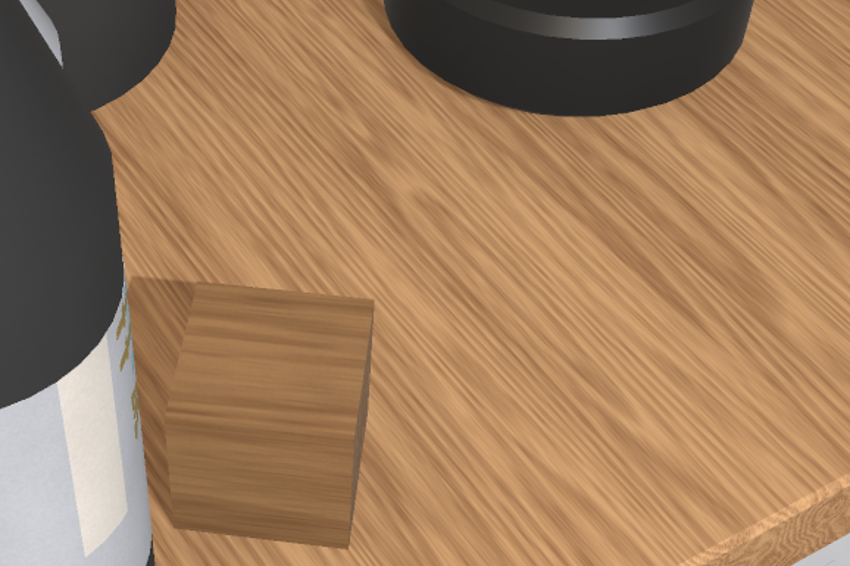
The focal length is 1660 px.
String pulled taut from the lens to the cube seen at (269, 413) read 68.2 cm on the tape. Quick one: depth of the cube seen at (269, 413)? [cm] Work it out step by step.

Distance ≈ 68.2 cm (given)
Answer: 68.2 cm
